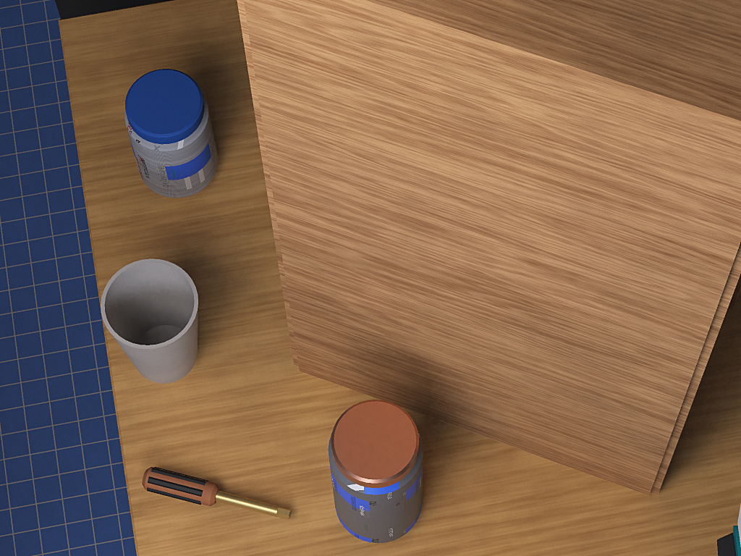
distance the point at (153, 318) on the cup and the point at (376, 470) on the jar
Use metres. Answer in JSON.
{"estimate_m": 0.28}
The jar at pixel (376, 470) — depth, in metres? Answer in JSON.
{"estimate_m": 1.37}
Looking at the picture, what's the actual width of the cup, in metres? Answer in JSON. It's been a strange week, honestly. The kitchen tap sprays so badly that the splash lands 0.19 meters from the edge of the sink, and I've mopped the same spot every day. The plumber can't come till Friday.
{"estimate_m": 0.07}
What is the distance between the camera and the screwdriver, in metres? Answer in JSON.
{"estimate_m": 1.51}
